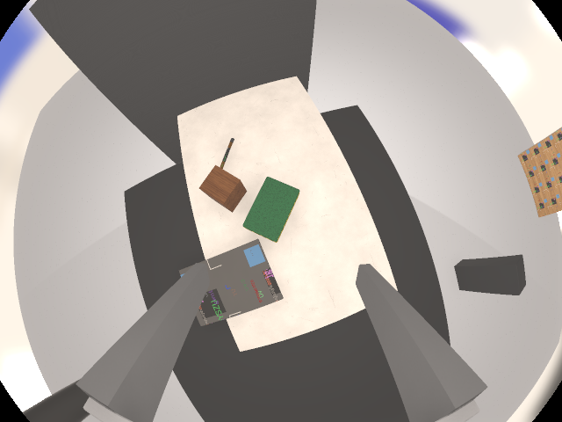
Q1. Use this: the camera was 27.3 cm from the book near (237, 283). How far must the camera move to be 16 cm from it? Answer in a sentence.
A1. Going by the figure you gave, it's 11.3 cm.

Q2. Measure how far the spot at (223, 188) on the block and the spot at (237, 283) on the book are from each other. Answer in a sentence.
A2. I get 13.4 cm.

